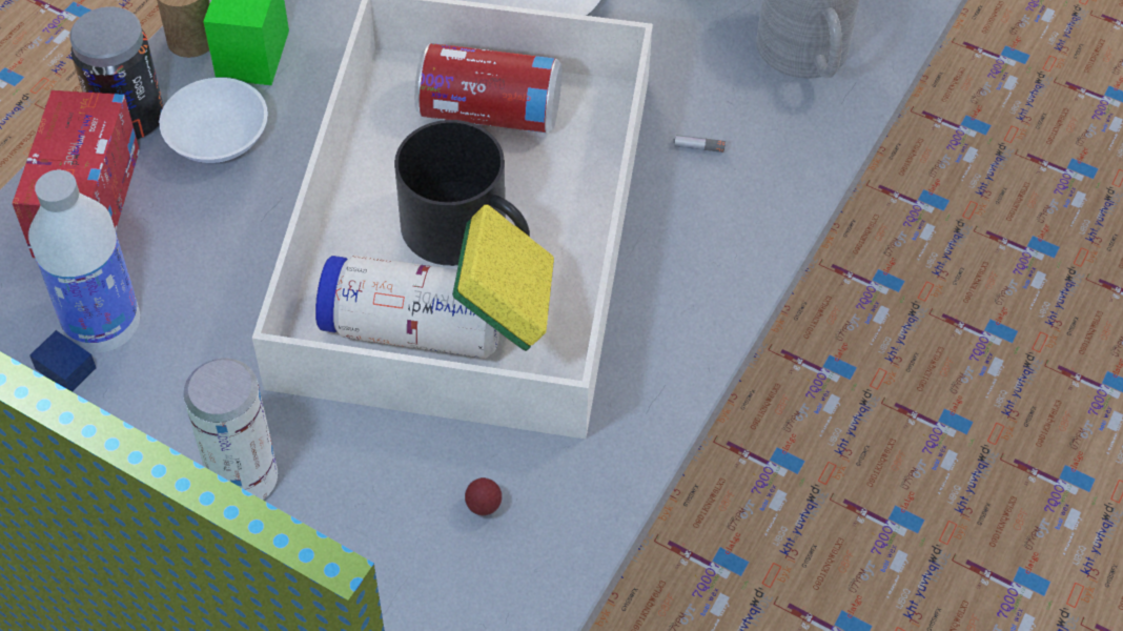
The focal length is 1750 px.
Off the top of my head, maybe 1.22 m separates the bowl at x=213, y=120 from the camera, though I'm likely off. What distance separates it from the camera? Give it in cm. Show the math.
Physical size: about 9.4 cm
Opposite edges: (160, 120), (266, 120)
Size in pixels = 266 - 160 = 106 px
Distance = focal length * physical size / size in pixels = 1750 * 9.4 / 106 = 155.2 cm
